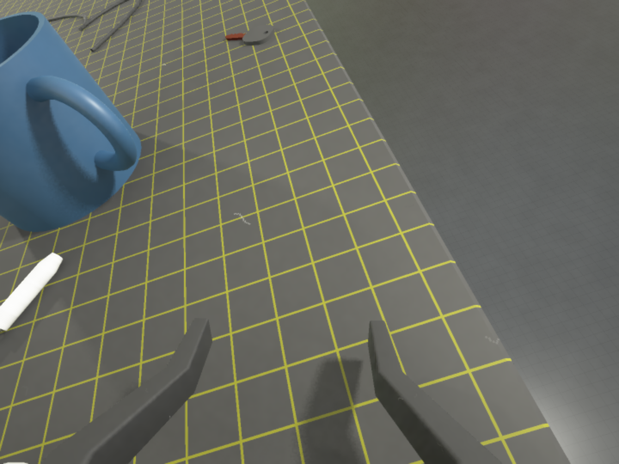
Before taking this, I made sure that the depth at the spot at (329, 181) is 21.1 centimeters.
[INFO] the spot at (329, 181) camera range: 21.1 centimeters
